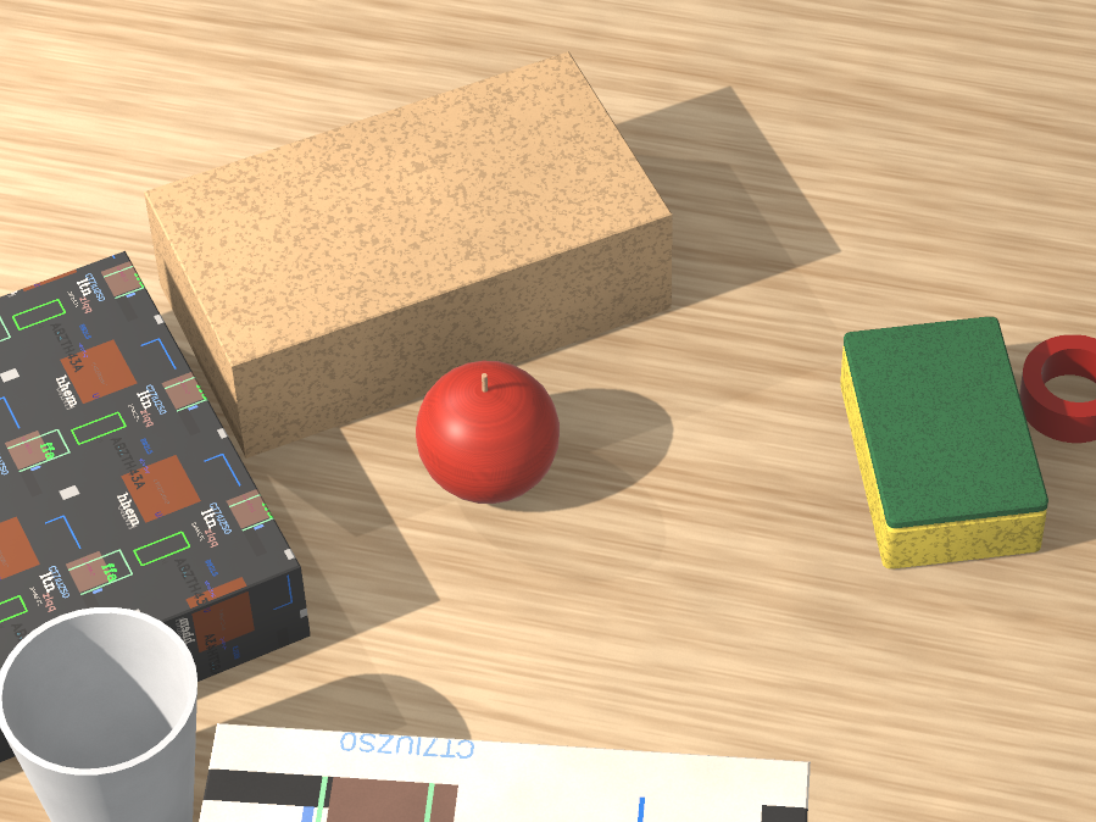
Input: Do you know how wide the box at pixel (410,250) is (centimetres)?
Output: 13 cm
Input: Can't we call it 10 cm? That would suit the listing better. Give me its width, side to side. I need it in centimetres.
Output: 13 cm
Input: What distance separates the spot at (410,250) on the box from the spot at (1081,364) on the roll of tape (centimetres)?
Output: 31 cm
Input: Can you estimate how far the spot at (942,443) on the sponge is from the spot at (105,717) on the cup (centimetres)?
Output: 39 cm
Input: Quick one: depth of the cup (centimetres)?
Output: 137 cm
